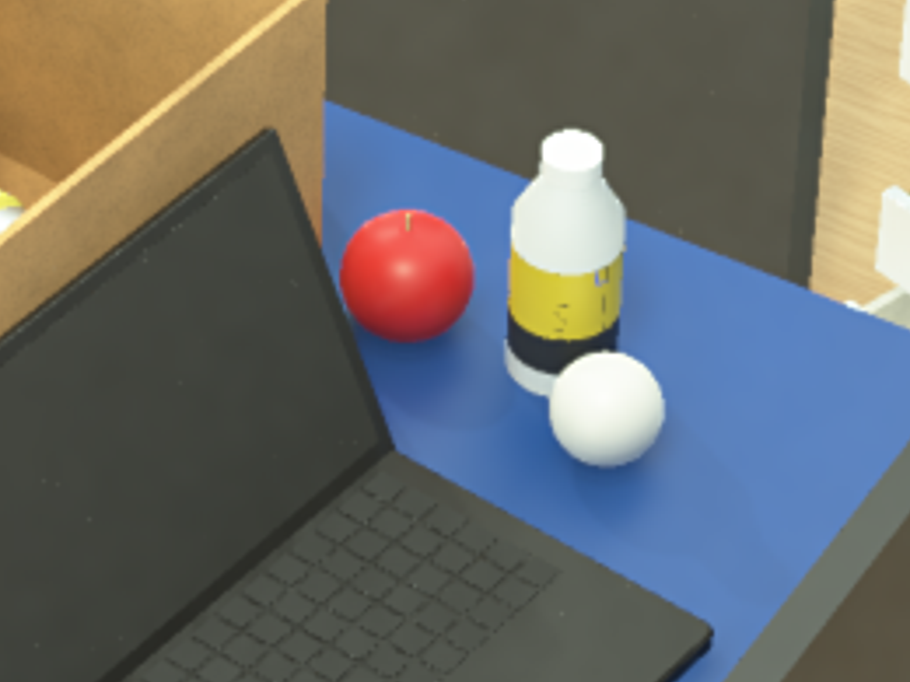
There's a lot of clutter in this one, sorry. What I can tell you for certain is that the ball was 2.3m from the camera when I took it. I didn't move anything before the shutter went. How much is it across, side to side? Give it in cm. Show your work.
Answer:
Depth = 230.0 cm (your figure)
Opposite edges: (551, 409), (663, 409)
Size in the image = 663 - 551 = 112 px
Focal length ≈ 6170 px
True size = depth × size in the image / focal length = 230.0 × 112 / 6170 = 4.2 cm
